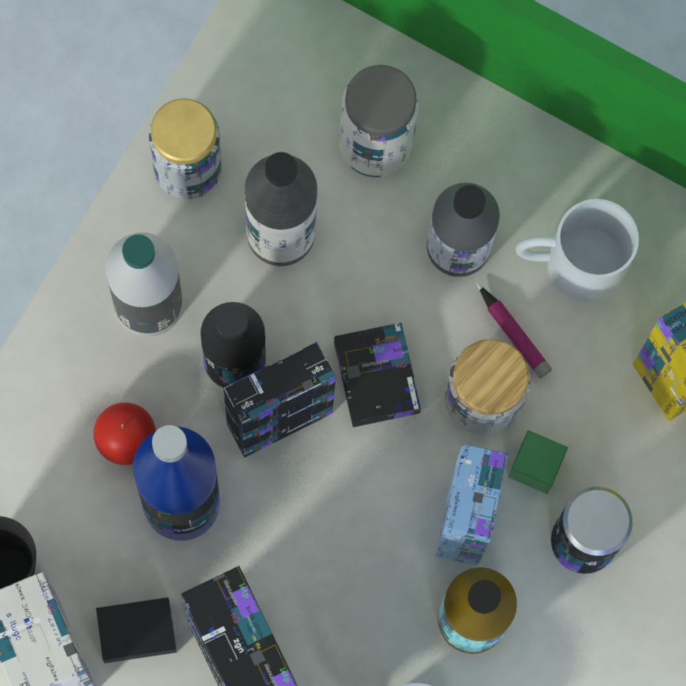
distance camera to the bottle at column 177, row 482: 2.37 meters.
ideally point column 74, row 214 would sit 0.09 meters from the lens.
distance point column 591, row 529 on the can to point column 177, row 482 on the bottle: 0.4 meters.
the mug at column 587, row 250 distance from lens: 2.66 meters.
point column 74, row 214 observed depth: 3.58 meters.
